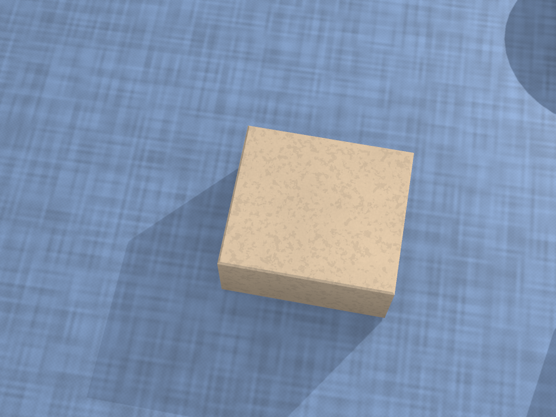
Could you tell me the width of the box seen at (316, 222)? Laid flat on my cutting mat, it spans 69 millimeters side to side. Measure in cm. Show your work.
Real span = 6.9 cm (your figure)
No estimate is needed, so the answer is 6.9 cm.
